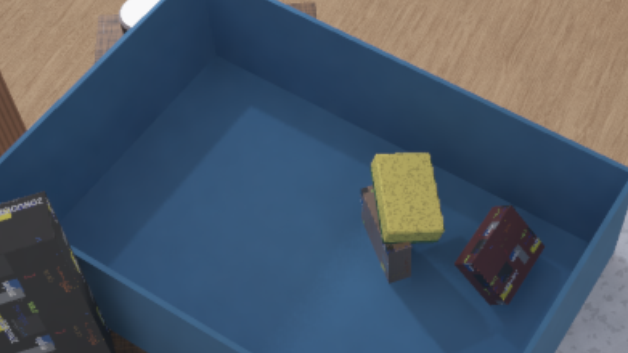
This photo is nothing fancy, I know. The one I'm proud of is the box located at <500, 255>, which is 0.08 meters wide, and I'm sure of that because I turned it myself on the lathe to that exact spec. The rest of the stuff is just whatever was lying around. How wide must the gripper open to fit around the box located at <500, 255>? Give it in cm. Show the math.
True span: about 8.0 cm (your figure)
So the width is 8.0 cm.
